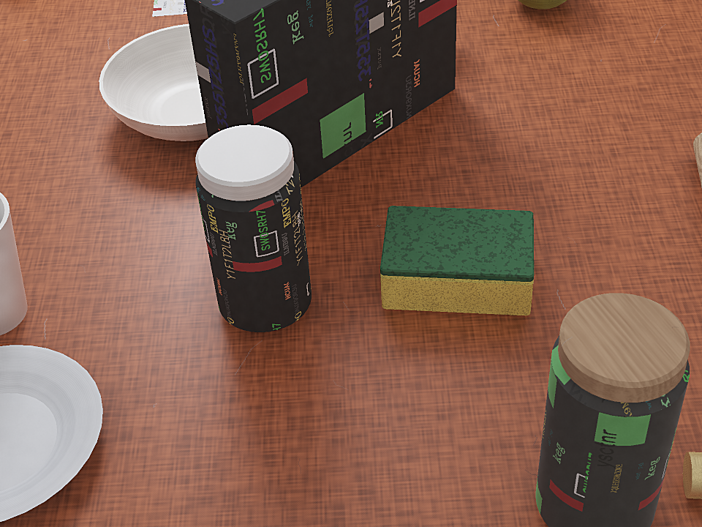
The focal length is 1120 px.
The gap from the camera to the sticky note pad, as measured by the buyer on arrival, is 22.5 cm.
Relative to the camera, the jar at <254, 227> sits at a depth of 68.8 cm.
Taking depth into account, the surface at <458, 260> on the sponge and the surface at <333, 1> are 20.6 cm apart.
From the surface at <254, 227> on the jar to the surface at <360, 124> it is 22.3 cm.
